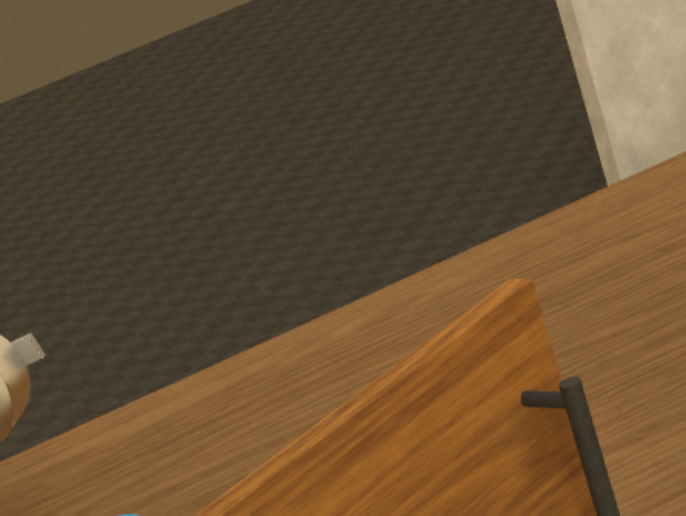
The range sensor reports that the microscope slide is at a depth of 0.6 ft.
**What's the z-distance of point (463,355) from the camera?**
4.2 ft, roughly.

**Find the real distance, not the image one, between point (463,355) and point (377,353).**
Roughly 2.3 ft in a straight line.

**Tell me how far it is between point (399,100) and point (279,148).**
That's roughly 0.8 ft.

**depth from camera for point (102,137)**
Maybe 17.4 ft.

